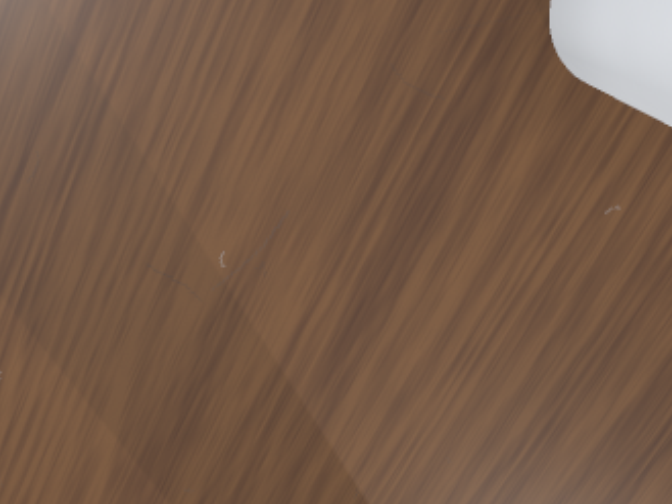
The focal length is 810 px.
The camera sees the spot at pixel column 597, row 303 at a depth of 28.4 cm.
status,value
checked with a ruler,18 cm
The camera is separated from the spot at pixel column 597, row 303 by 18 cm.
